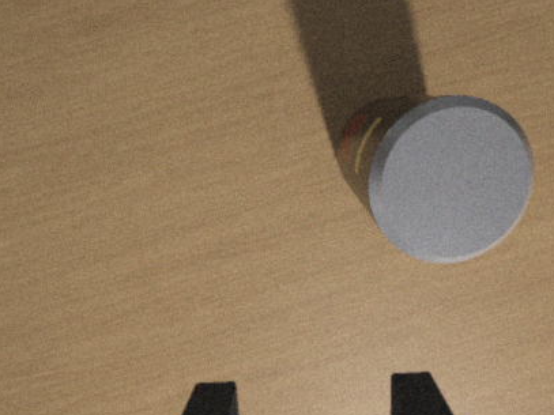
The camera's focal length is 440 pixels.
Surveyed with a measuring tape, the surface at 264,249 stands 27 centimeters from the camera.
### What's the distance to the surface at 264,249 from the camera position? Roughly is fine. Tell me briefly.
The range from the camera to the surface at 264,249 is 27 centimeters.

